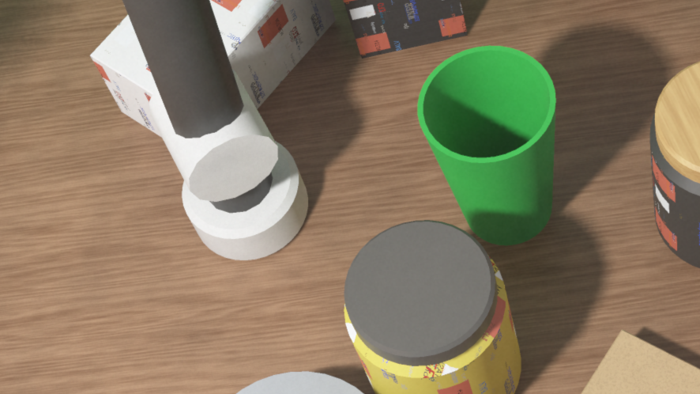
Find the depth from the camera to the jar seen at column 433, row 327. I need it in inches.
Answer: Somewhere near 32.5 inches.
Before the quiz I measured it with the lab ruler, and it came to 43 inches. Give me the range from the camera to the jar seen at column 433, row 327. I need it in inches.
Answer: You said it's 43 inches.
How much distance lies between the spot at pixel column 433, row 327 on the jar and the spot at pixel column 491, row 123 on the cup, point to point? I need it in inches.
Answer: Straight line: 8.5 inches.
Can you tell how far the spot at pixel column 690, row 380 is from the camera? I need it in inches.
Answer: 45.6 inches.
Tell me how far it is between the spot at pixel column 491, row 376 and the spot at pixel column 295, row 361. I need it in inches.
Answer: Straight line: 7 inches.
